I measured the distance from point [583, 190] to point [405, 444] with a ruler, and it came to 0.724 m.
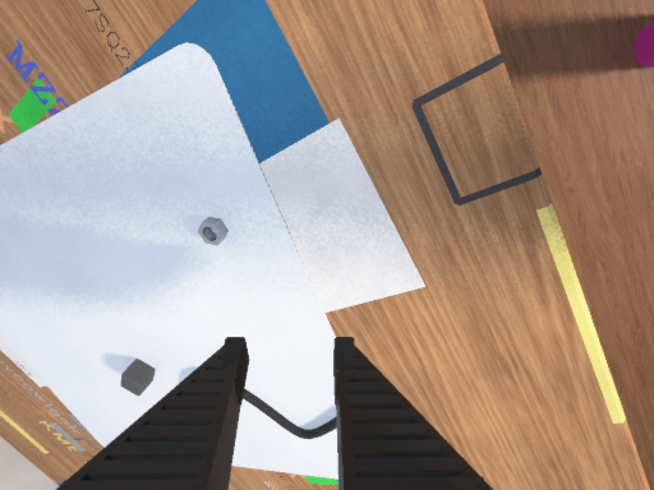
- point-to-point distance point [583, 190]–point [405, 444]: 0.724 m
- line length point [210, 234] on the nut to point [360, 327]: 0.071 m
